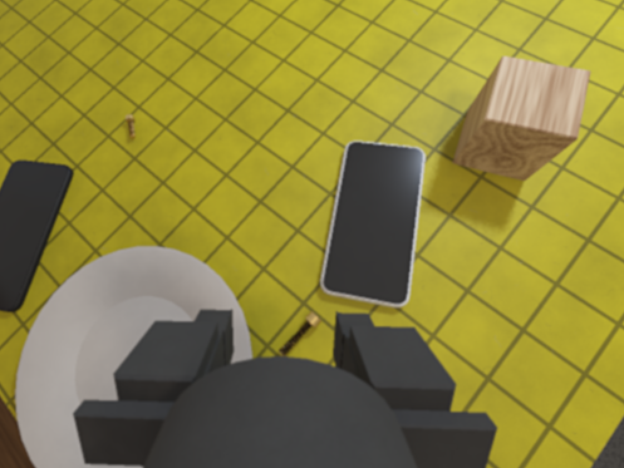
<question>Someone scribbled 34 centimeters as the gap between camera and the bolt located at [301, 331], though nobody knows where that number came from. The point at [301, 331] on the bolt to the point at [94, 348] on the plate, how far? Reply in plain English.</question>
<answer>Estimated: 18.7 centimeters.</answer>
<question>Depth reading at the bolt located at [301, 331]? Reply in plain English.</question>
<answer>I'd estimate 25.3 centimeters.</answer>
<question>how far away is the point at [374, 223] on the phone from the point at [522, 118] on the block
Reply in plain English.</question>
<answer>It's about 12.7 centimeters.</answer>
